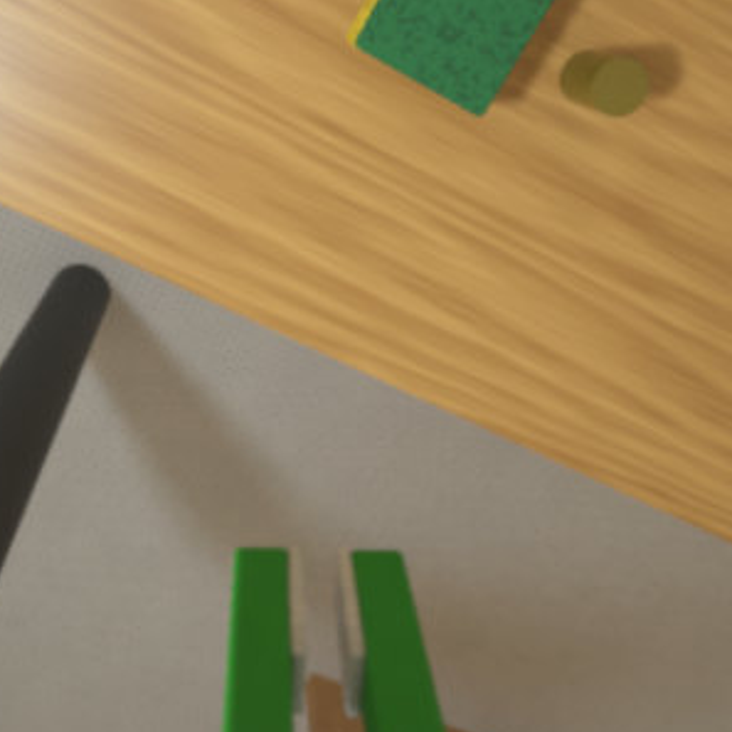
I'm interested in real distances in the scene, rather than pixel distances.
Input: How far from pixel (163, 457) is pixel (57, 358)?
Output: Roughly 468 mm in a straight line.
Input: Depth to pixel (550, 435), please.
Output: It's about 513 mm away.
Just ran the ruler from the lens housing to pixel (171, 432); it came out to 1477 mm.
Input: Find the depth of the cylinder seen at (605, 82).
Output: Depth: 404 mm.
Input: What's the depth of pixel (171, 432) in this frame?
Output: You said it's 1477 mm.
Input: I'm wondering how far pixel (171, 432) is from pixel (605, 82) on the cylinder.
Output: It comes to 1176 mm.
